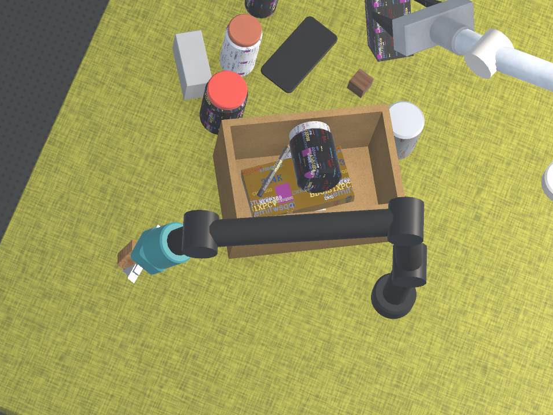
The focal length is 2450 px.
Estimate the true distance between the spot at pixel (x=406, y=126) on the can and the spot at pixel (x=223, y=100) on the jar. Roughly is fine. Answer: roughly 0.3 m
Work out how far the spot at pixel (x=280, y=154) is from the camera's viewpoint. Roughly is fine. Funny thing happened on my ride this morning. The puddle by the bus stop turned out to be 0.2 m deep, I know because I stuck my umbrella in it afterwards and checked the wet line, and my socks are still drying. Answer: roughly 4.5 m
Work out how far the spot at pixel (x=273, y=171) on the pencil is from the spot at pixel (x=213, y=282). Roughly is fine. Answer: roughly 0.2 m
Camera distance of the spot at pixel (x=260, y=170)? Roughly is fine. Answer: roughly 4.3 m
